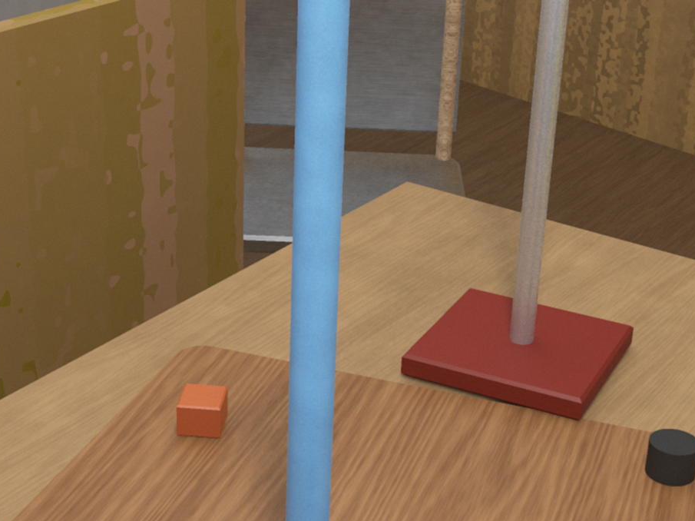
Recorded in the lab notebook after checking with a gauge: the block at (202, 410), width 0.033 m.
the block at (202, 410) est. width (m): 0.033
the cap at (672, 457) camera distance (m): 0.923
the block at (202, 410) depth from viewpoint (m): 0.947
